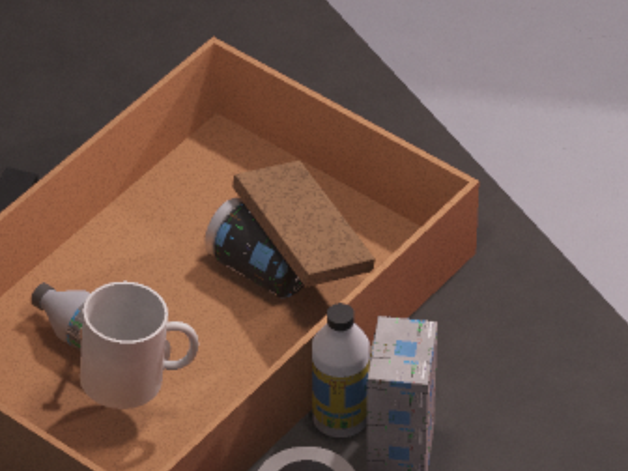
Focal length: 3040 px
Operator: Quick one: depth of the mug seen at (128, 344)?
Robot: 3.27 m.
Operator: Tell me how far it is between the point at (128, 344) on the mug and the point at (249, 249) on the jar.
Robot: 0.29 m.
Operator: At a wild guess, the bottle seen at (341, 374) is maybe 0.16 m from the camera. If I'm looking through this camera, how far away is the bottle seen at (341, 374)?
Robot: 3.32 m.
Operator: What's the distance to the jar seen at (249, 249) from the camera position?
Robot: 3.5 m.
